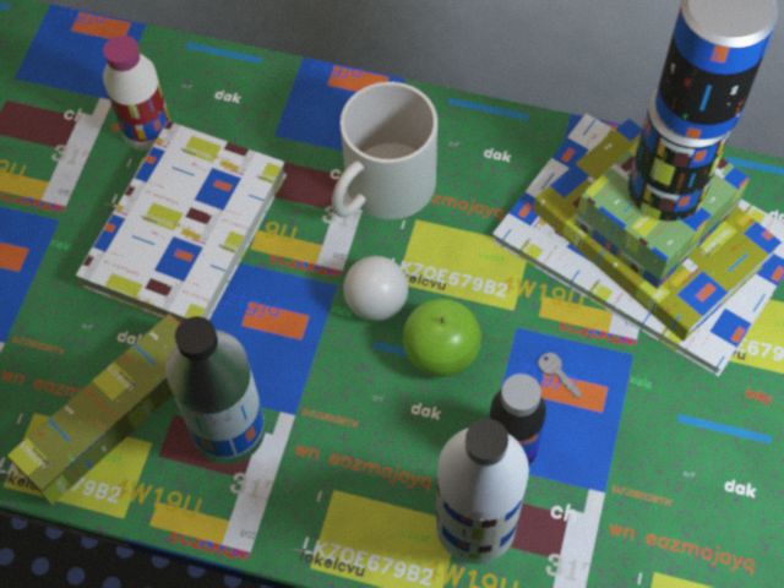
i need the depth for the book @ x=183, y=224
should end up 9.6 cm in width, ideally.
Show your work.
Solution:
Actual span ≈ 12.5 cm
Edge pixels: (125, 193), (242, 256)
Span in the image = √((242 - 125)² + (256 - 193)²) = 133 px
Focal length ≈ 1310 px
Distance from the camera = focal length · actual span / span in the image = 1310 · 12.5 / 133 = 123.1 cm
